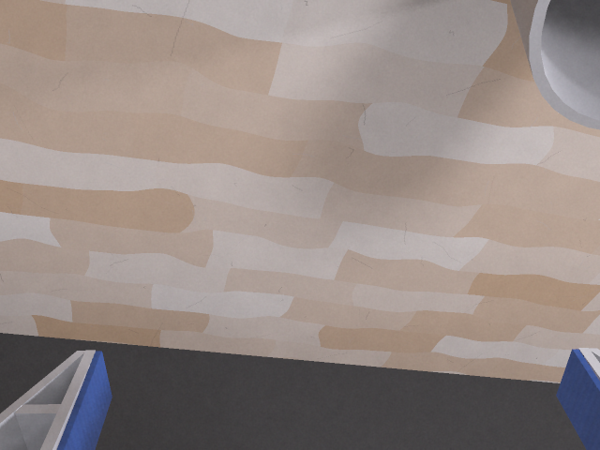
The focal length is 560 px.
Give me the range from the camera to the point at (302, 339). 40.4 centimetres.
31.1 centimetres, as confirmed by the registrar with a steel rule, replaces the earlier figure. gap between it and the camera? 31.1 centimetres.
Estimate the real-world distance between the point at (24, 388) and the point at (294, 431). 14 centimetres.
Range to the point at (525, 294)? 28.8 centimetres.
